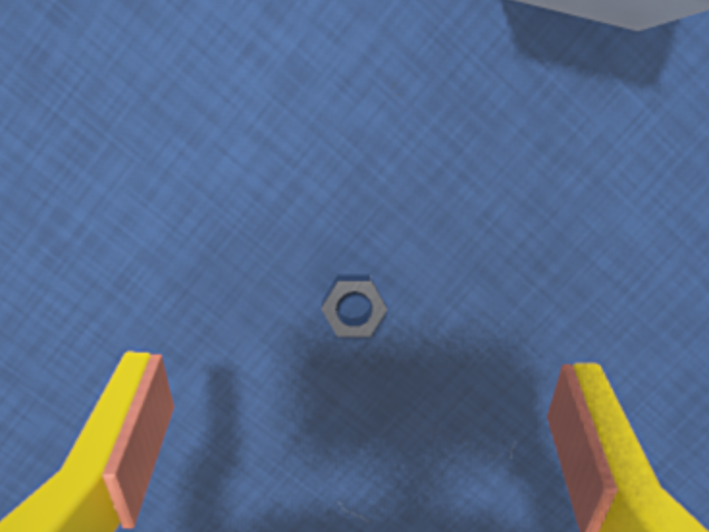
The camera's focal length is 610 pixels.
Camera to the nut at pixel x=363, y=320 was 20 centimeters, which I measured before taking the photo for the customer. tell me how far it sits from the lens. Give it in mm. 200
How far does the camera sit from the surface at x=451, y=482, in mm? 221
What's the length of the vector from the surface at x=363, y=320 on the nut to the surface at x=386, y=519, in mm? 78
